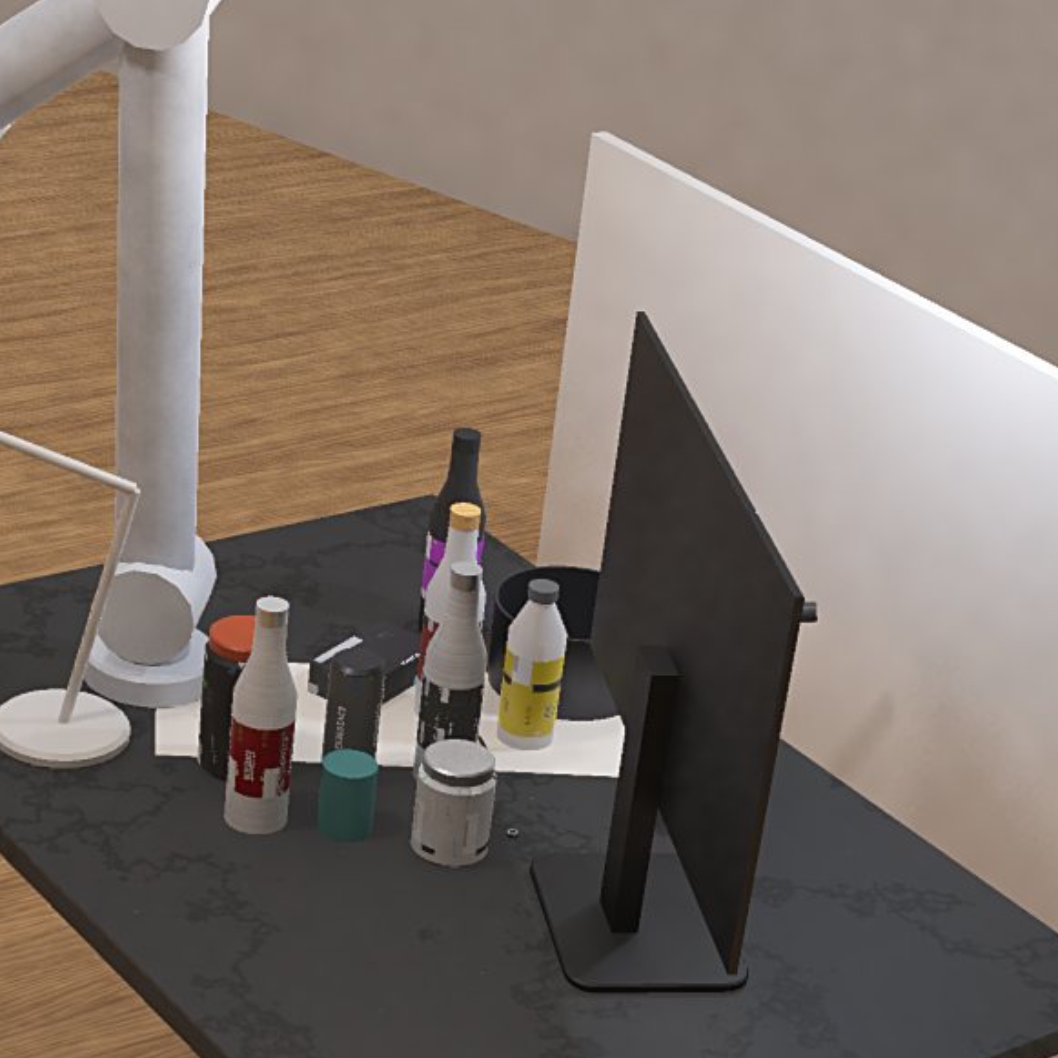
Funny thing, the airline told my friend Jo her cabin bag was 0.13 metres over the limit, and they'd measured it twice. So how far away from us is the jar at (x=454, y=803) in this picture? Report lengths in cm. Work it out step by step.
True span ~ 12.0 cm
Opposite edges: (445, 866), (462, 740)
Span in the image = sqrt((462 - 445)**2 + (866 - 740)**2) = 127 px
Focal length ~ 2970 px
Distance = focal length * true span / span in the image = 2970 * 12.0 / 127 = 280.6 cm
